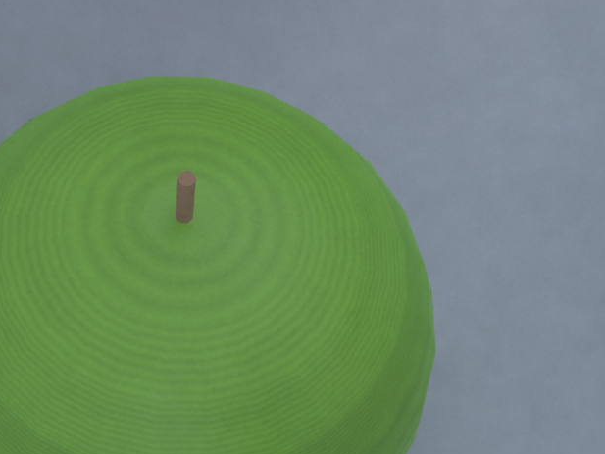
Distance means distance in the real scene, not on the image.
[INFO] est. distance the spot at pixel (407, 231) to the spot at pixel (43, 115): 2.3 inches.
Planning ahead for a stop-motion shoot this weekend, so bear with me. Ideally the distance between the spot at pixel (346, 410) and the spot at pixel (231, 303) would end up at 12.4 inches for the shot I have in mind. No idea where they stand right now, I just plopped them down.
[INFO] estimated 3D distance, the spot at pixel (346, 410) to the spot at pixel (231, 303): 0.9 inches.
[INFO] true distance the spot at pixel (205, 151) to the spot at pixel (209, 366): 1.3 inches.
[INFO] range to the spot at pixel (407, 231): 14.5 inches.
